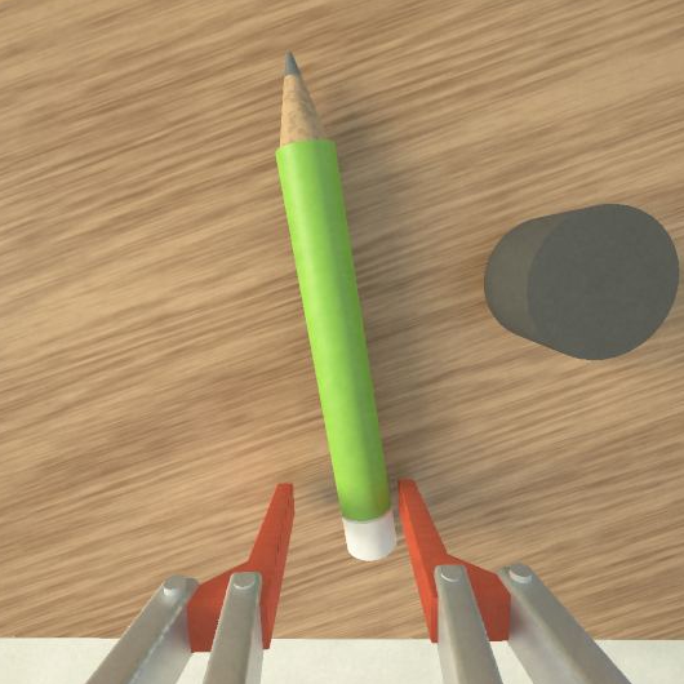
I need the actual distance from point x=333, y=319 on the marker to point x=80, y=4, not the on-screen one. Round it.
4 inches
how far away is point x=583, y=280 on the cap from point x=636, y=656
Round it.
6 inches
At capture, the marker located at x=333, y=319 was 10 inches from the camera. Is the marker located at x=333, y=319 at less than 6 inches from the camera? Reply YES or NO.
NO
